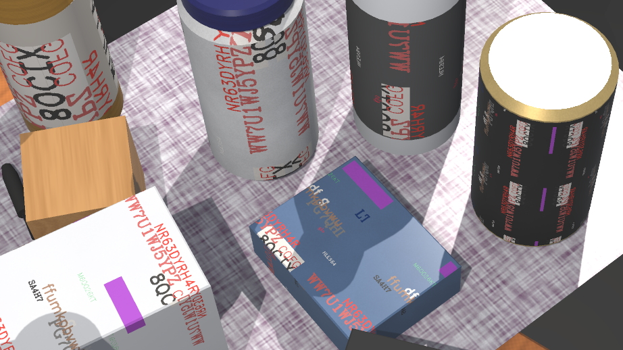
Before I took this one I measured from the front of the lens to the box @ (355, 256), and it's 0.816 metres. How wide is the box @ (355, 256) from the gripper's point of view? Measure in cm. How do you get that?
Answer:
Distance from the camera ≈ 81.6 cm, as given
Endpoints: (300, 192), (414, 324)
Span in pixels = √((414 - 300)² + (324 - 192)²) = 174 px
Focal length ≈ 1280 px
Physical span = distance from the camera · span in pixels / focal length = 81.6 · 174 / 1280 = 11.1 cm
